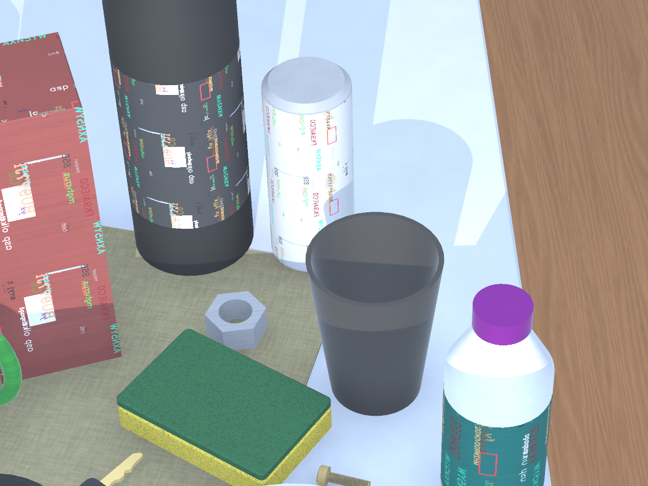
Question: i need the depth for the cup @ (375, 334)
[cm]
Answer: 91.5

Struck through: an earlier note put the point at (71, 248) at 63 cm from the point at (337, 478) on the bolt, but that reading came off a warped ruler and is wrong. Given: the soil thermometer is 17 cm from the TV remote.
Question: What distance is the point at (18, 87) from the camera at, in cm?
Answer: 89.6

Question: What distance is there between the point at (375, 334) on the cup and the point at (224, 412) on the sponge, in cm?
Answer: 9.9

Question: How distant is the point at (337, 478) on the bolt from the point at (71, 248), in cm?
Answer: 19.5

